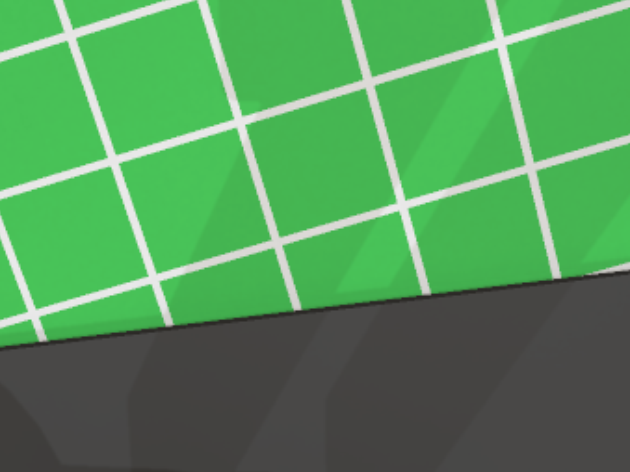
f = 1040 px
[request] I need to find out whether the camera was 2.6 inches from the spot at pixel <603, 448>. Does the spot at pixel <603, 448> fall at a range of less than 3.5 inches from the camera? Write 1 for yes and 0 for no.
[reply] 0
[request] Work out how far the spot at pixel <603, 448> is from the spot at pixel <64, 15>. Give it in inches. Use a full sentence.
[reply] A string stretched from the spot at pixel <603, 448> to the spot at pixel <64, 15> would measure 3.2 inches.
